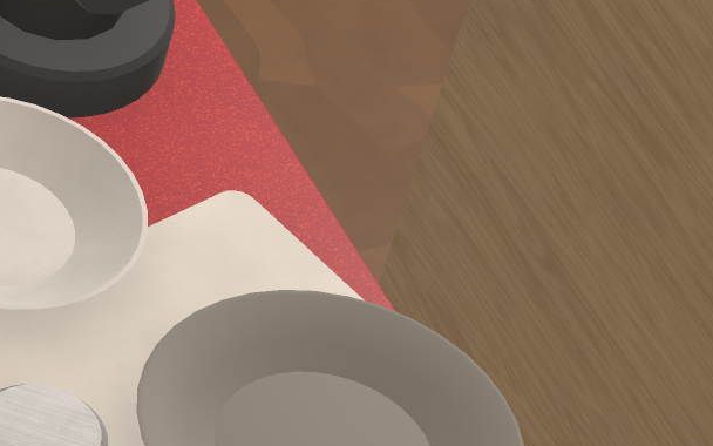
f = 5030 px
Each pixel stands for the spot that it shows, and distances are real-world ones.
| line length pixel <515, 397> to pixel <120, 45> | 65 centimetres |
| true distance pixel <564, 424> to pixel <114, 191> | 65 centimetres |
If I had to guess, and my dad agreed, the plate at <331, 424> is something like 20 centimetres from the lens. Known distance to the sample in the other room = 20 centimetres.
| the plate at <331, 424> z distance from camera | 264 centimetres |
